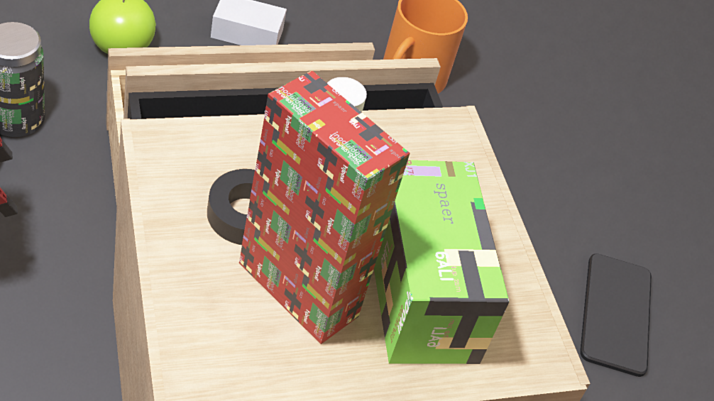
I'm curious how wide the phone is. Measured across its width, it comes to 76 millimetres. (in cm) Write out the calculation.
Real size = 7.6 cm (given)
So the width is 7.6 cm.
